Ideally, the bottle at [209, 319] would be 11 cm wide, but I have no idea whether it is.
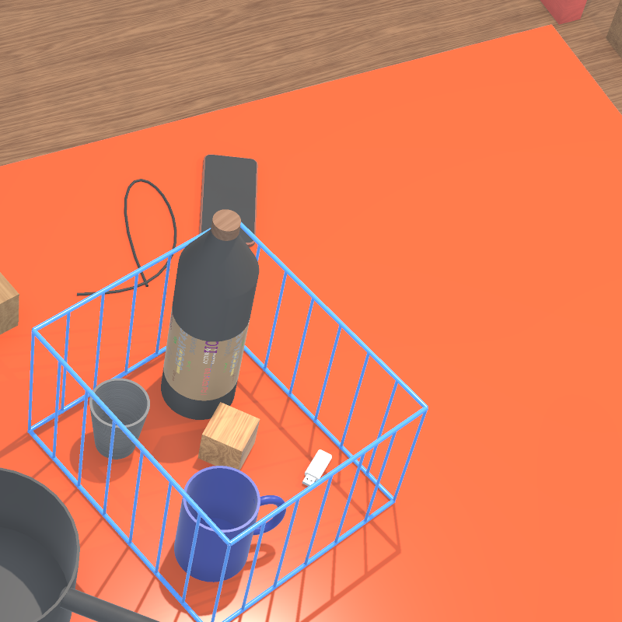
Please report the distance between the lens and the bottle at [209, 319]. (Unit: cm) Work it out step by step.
Real span ≈ 8.5 cm
Edges: (172, 308), (249, 319)
Apparent span = √((249 - 172)² + (319 - 308)²) = 78 px
Focal length ≈ 1750 px
Distance from the camera = focal length · real span / apparent span = 1750 · 8.5 / 78 = 190.7 cm
